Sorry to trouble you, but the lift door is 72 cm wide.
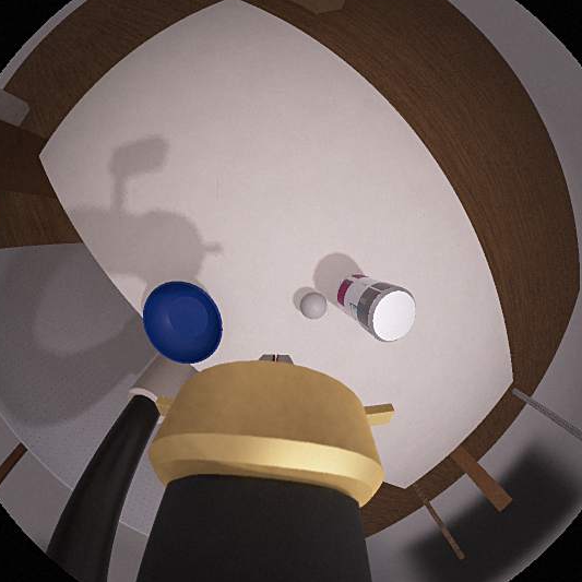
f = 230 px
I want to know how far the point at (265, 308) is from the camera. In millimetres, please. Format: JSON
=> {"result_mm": 338}
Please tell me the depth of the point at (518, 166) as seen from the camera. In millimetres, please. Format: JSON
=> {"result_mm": 1135}
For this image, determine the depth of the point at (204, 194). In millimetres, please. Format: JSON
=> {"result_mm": 293}
